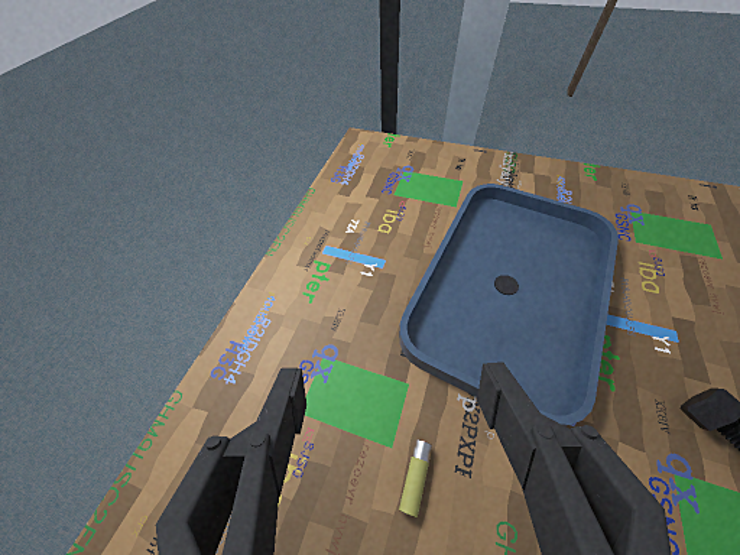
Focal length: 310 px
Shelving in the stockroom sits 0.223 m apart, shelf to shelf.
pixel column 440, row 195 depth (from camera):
0.434 m.
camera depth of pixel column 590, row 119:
2.108 m.
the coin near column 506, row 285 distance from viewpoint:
0.342 m.
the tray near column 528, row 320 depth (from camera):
0.32 m.
